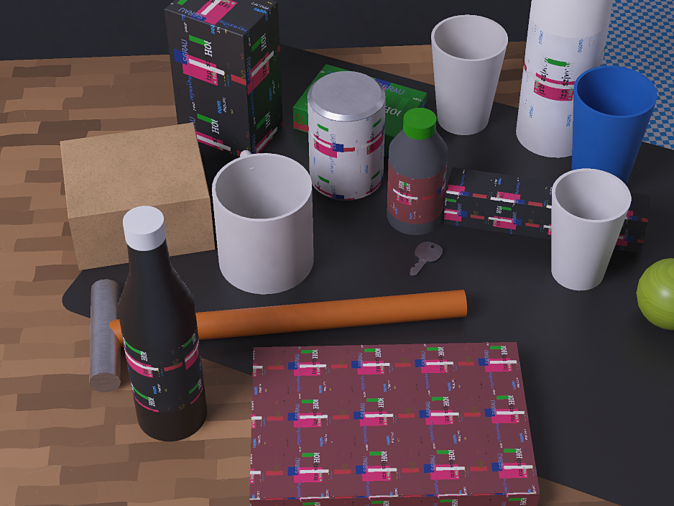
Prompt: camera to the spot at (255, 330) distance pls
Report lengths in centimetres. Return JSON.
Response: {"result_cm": 119.4}

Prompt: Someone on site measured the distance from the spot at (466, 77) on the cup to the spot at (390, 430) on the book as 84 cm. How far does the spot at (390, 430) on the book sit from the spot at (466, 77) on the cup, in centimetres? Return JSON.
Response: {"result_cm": 84}

